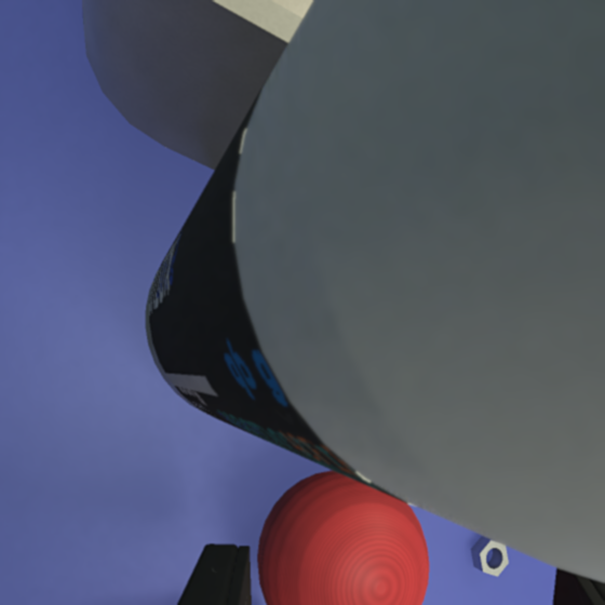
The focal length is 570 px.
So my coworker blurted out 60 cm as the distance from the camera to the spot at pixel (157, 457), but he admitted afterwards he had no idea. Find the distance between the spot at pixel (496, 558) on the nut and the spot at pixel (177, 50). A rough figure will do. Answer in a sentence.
Measured in 3D, the distance from the spot at pixel (496, 558) on the nut to the spot at pixel (177, 50) is 17 cm.
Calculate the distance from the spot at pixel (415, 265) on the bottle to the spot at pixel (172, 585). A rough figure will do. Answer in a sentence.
The 3D distance between the spot at pixel (415, 265) on the bottle and the spot at pixel (172, 585) comes to 15 cm.
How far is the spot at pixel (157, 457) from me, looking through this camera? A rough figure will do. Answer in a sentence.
The z-distance from the camera to the spot at pixel (157, 457) is 15 cm.
